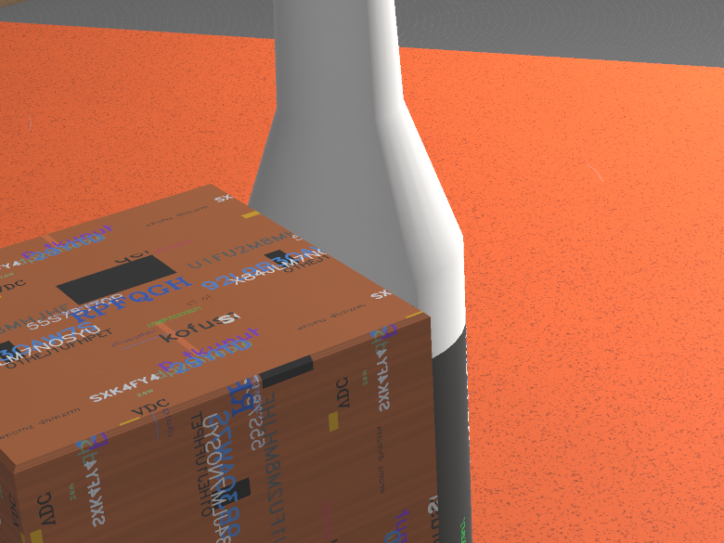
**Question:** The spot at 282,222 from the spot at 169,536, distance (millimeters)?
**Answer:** ~171 millimetres

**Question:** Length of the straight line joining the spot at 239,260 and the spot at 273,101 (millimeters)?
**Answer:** ~646 millimetres

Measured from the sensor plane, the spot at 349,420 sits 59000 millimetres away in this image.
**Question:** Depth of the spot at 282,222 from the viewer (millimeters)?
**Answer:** ~420 millimetres

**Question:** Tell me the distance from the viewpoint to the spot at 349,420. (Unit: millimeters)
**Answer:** It looks closer to 270 millimetres, so I'd double-check that 59000 millimetres.

